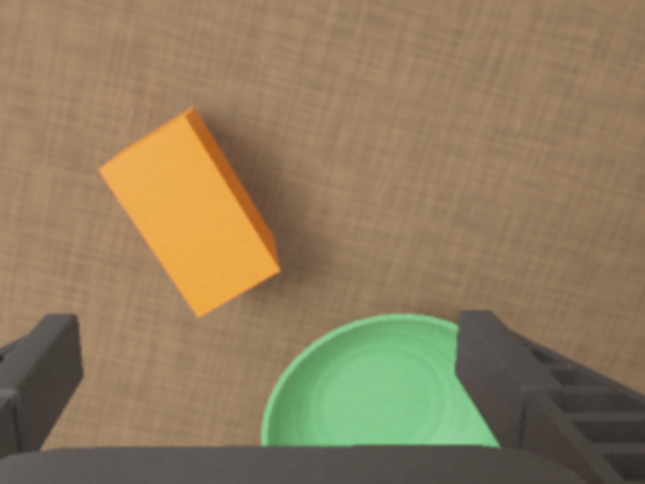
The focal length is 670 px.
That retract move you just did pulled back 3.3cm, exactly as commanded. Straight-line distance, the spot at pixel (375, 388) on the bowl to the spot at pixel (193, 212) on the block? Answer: About 17.9cm
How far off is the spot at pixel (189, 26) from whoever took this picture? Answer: About 35.7cm
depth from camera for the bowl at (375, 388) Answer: About 42.3cm
